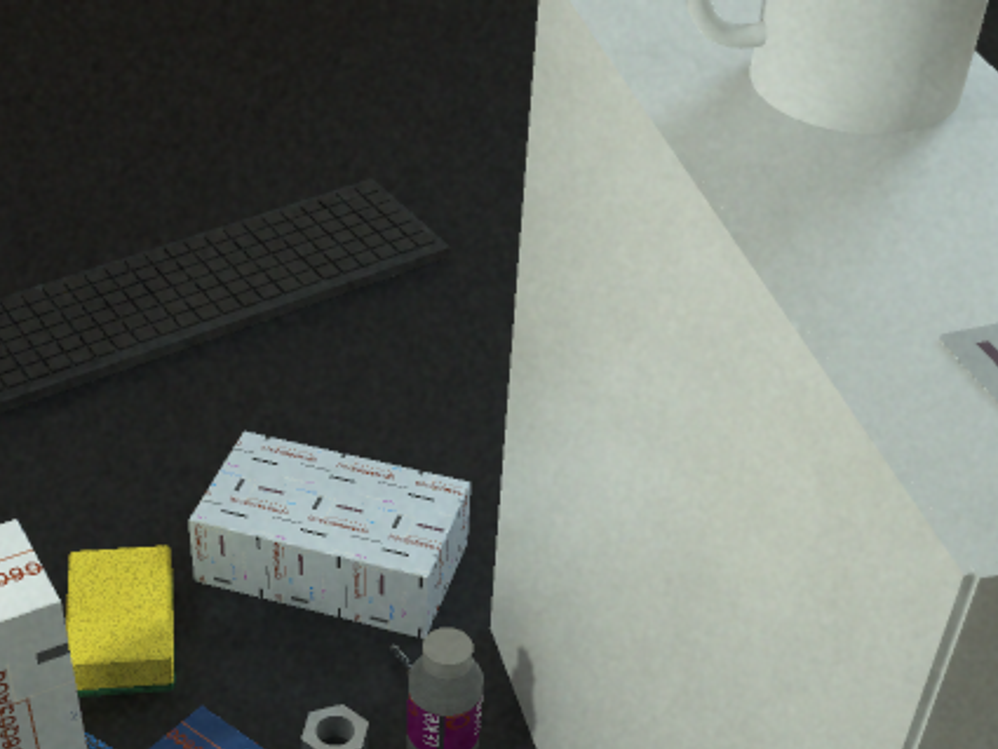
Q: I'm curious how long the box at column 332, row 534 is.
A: ~17.8cm
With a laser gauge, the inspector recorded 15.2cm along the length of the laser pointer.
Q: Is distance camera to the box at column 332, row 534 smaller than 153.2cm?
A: yes
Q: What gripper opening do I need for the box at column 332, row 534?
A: ~11.4cm
